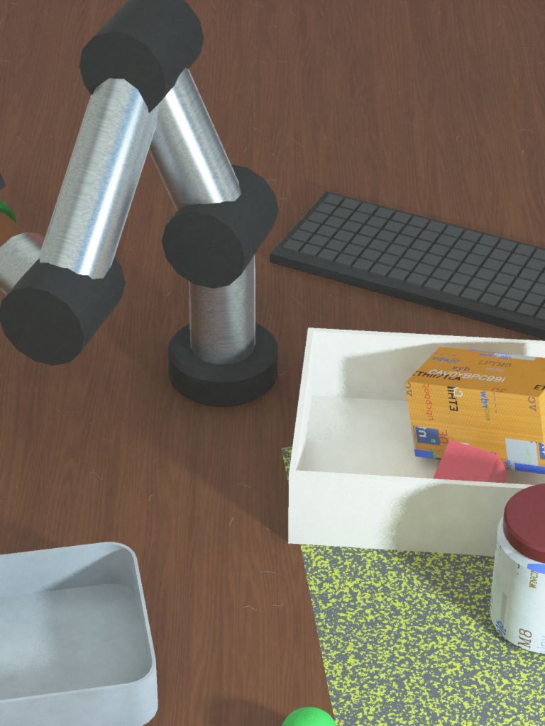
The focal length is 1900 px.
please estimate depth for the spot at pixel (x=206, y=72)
2.21 m.
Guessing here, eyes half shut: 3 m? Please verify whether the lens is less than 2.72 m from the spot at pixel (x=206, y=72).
Yes.
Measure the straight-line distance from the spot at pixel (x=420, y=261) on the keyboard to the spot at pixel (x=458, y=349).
0.24 m.
